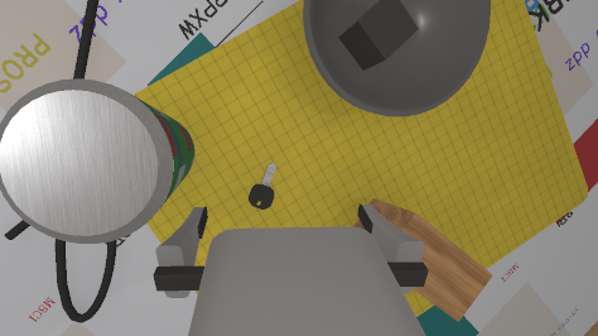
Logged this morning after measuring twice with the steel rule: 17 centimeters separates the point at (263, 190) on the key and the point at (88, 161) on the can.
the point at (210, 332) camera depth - 7.4 centimeters
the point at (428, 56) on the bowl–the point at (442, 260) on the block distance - 17 centimeters
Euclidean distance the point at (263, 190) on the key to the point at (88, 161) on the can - 17 centimeters
